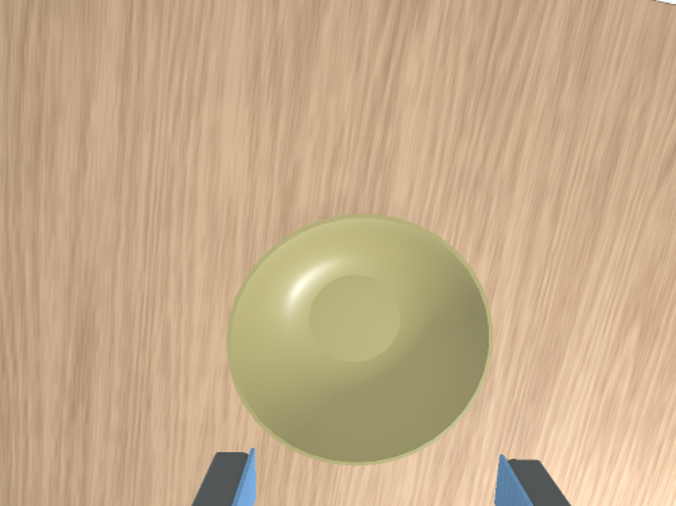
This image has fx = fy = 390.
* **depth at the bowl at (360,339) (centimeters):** 33.5
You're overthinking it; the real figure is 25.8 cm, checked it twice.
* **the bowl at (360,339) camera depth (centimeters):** 25.8
